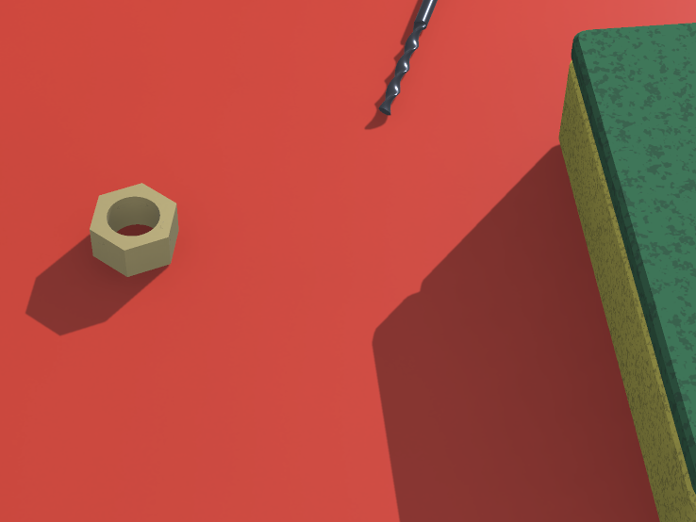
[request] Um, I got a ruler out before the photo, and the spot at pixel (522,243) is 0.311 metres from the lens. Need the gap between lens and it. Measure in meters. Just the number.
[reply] 0.311
